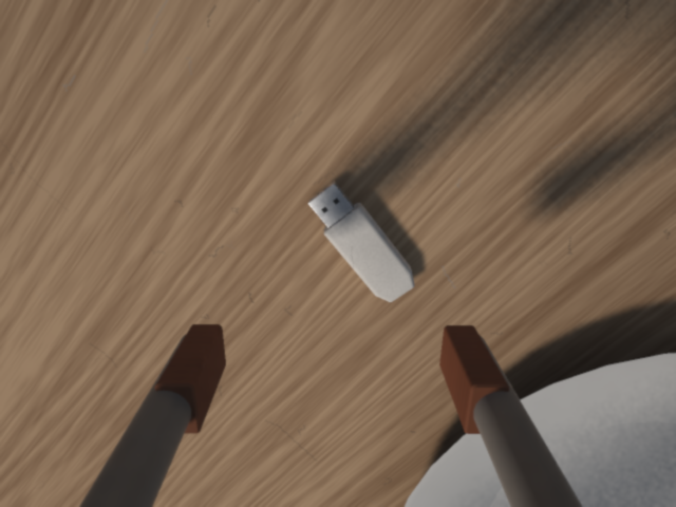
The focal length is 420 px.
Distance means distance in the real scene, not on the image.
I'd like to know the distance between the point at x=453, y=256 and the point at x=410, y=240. 18 mm.
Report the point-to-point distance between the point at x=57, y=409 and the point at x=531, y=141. 235 mm.
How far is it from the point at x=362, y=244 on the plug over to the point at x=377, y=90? 54 mm.
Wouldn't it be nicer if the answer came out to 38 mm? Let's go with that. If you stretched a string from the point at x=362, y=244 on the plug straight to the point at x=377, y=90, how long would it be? 54 mm.
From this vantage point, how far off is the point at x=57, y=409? 199 mm.
